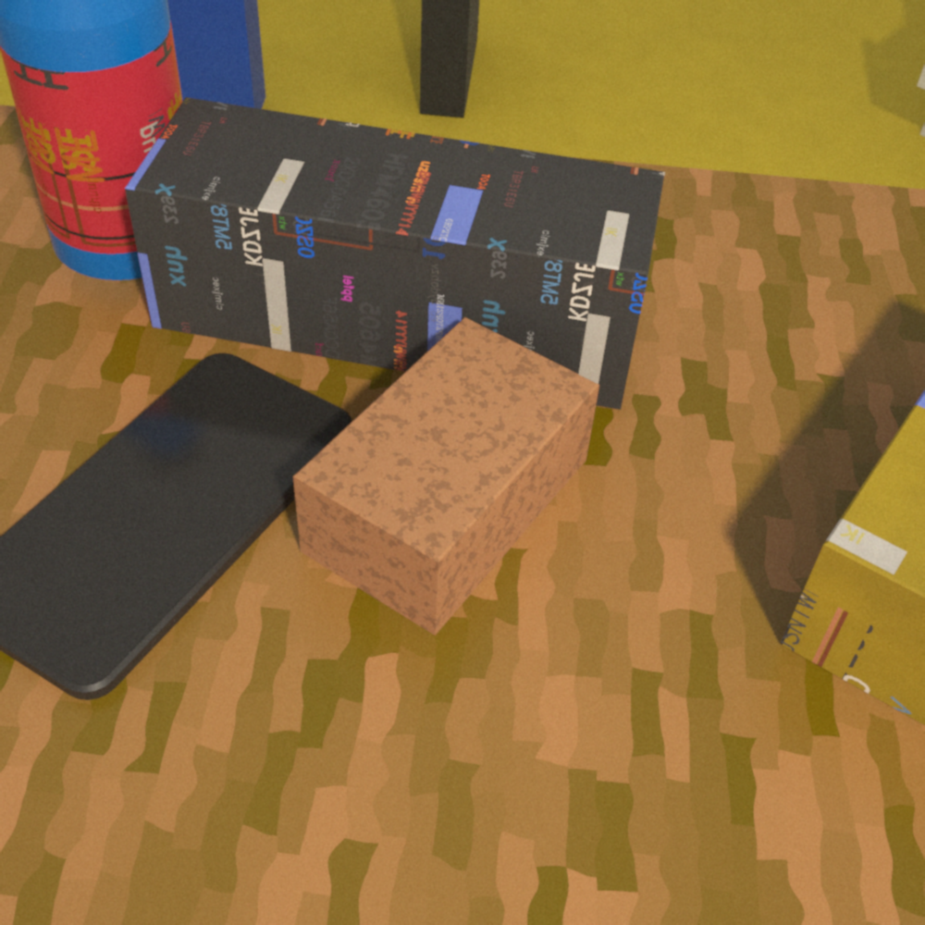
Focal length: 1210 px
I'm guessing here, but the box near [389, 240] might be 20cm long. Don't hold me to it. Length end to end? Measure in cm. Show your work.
Depth: about 46.2 cm
Endpoints: (129, 205), (644, 291)
Apparent size = sqrt((644 - 129)^2 + (291 - 205)^2) = 522 px
Physical size = depth * apparent size / focal length = 46.2 * 522 / 1210 = 19.9 cm
